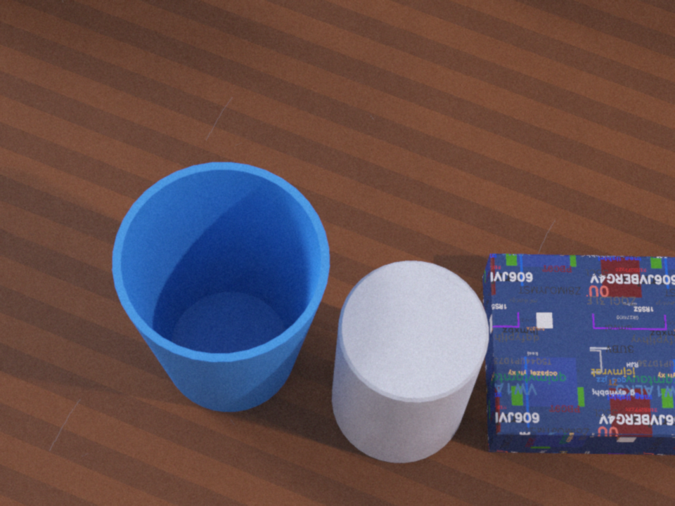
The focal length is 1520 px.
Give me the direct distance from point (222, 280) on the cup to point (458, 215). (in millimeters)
108 mm

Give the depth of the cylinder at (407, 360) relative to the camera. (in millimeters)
540 mm

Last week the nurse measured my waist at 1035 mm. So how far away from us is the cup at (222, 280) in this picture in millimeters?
624 mm

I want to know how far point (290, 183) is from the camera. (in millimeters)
658 mm

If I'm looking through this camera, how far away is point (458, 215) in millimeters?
655 mm

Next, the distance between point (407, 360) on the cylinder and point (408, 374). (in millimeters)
6 mm

